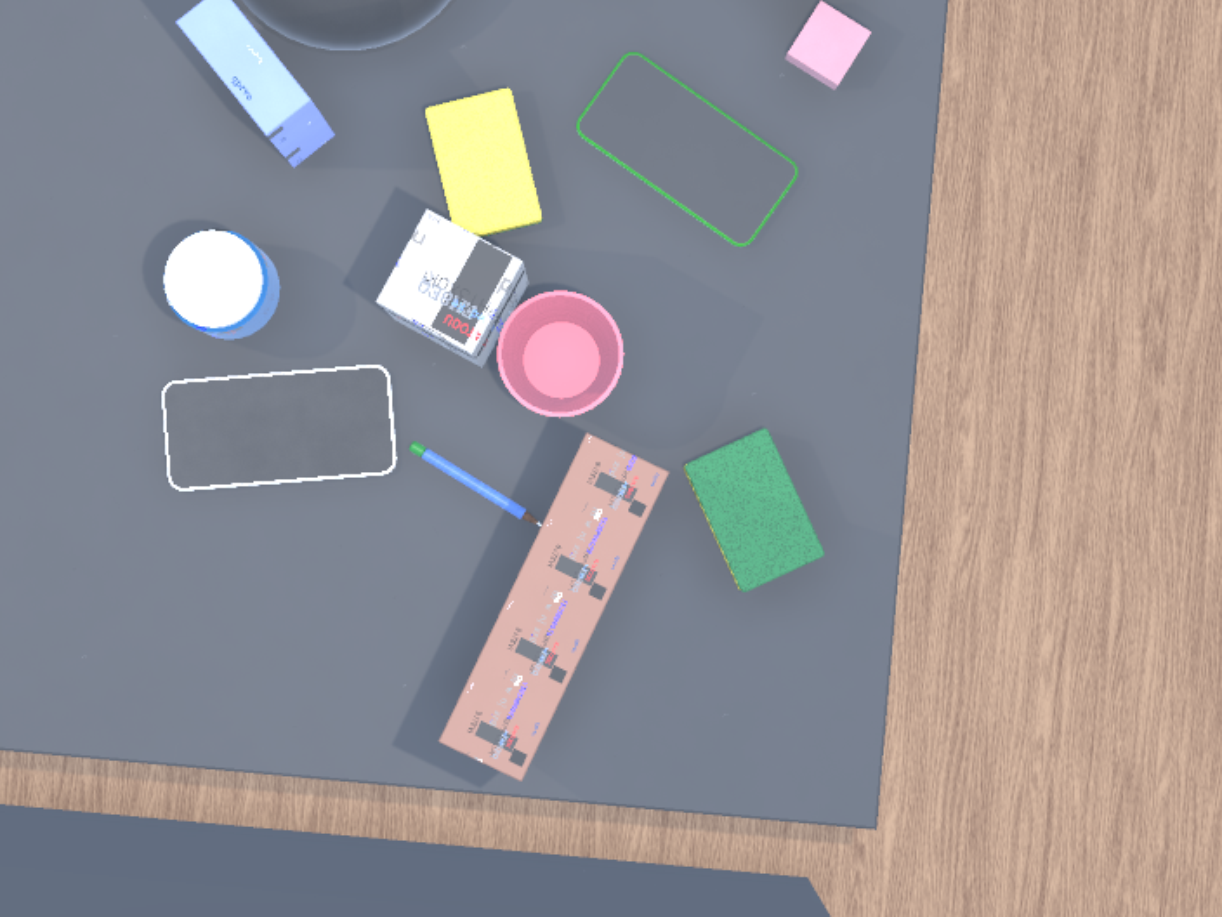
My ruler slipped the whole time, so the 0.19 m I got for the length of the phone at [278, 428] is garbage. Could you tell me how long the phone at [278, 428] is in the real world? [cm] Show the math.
Depth ≈ 217.5 cm
Edge pixels: (166, 436), (393, 418)
Size in the image = √((393 − 166)² + (436 − 418)²) = 228 px
Focal length ≈ 3170 px
Physical size = depth × size in the image ÷ focal length = 217.5 × 228 ÷ 3170 = 15.6 cm
